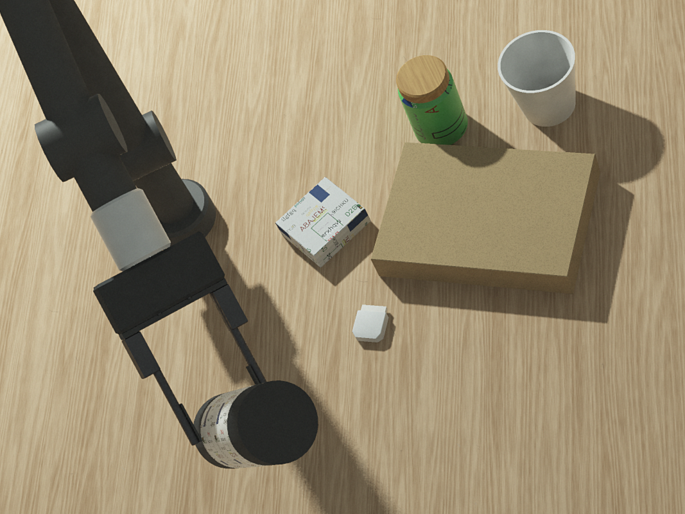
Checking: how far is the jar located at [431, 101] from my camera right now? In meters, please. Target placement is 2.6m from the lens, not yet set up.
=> 2m
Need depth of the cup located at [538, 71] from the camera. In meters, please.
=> 2.06m
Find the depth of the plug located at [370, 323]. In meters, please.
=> 1.96m
